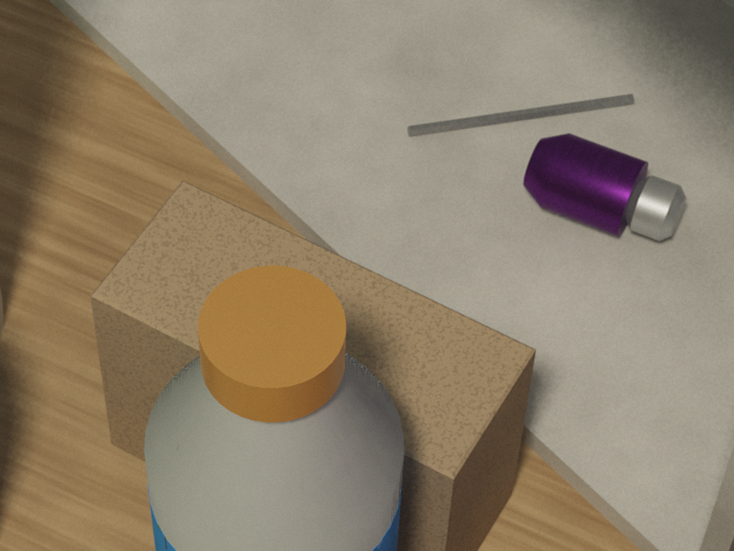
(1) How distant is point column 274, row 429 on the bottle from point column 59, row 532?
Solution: 15.4 centimeters.
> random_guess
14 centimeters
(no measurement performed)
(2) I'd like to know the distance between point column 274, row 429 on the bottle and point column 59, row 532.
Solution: 15.4 centimeters.
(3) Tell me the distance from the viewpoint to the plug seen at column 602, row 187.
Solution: 60 centimeters.
